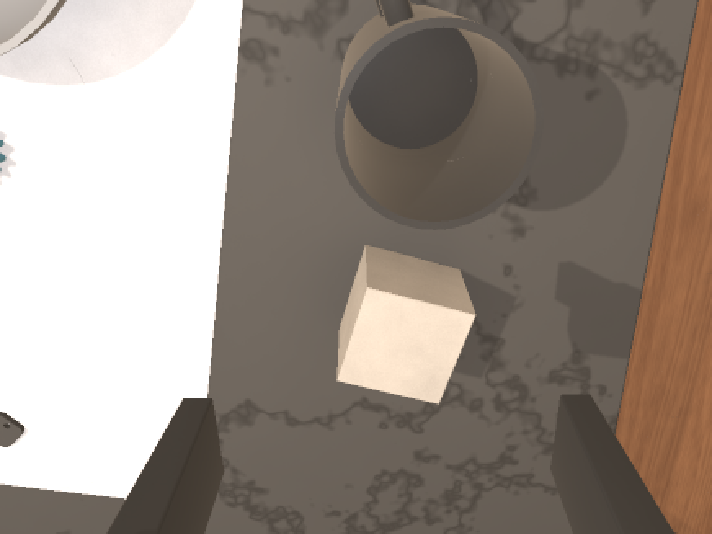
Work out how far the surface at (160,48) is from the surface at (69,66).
46 mm
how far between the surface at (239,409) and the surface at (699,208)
1079 mm
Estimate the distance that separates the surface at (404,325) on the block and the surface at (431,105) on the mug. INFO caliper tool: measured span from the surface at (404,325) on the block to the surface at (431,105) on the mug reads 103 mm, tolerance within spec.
103 mm
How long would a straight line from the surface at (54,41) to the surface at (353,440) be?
260 mm
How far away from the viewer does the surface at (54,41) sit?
288 mm
